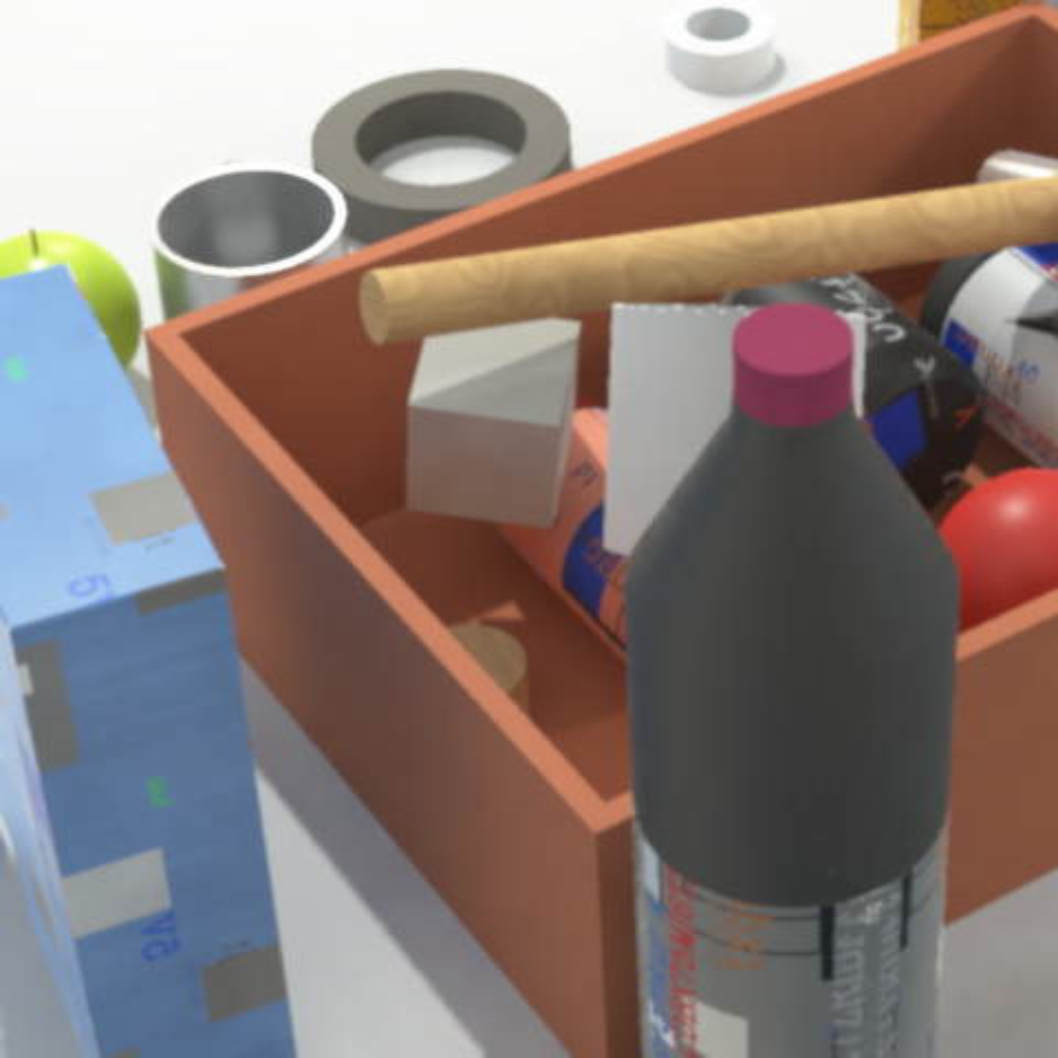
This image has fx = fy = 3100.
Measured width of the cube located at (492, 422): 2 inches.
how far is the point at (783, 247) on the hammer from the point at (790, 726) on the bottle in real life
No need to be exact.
approx. 12 inches
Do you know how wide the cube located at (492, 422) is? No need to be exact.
2 inches
